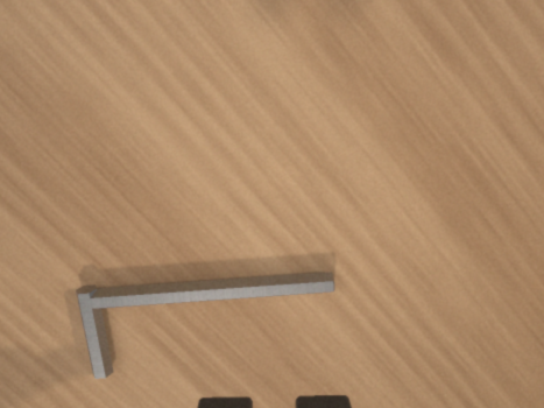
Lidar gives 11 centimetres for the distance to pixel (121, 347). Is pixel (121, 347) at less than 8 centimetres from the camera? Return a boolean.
False
